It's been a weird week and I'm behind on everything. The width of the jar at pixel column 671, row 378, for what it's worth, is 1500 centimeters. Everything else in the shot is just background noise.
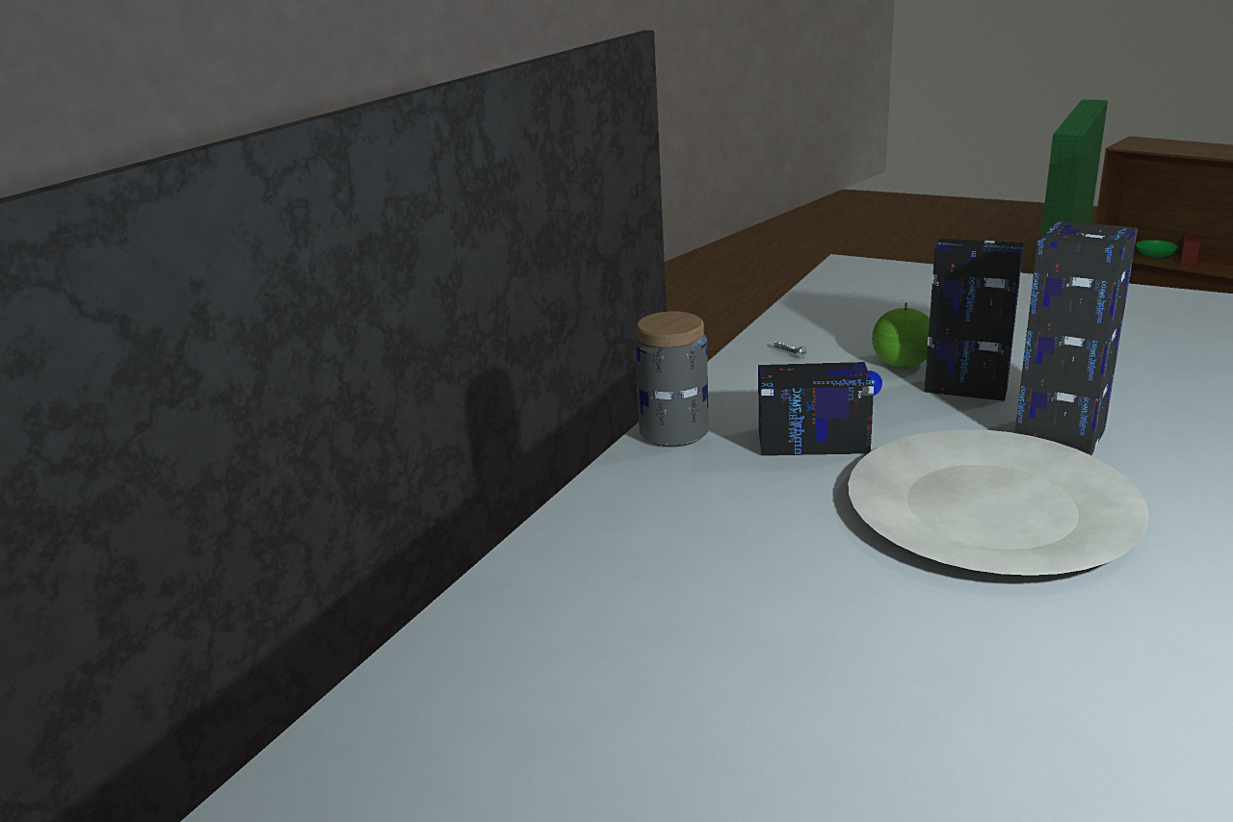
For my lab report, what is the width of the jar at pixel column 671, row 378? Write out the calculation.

1500 centimeters can't be right, so I'll go by the picture.
Depth ≈ 109.9 cm
Edge pixels: (637, 380), (707, 378)
Size in pixels = √((707 - 637)² + (380 - 378)²) = 70 px
Focal length ≈ 1030 px
True size = depth · size in pixels / focal length = 109.9 · 70 / 1030 = 7.5 cm
